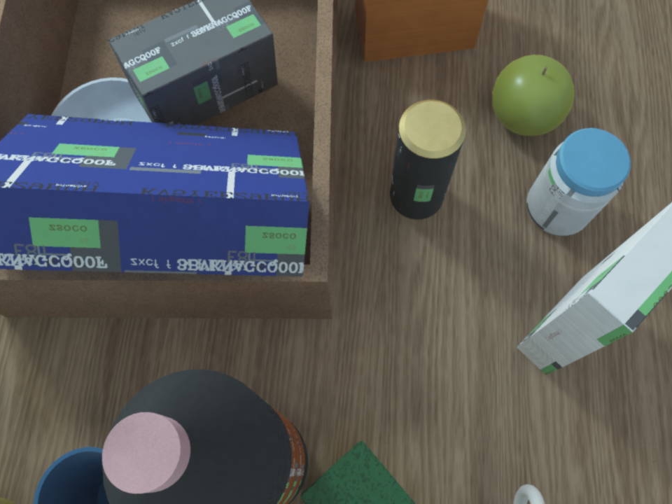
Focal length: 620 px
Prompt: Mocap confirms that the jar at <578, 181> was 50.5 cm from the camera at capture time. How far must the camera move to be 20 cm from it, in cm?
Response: That comes to 30.5 cm.

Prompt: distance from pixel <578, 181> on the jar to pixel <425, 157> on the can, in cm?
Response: It comes to 13.1 cm.

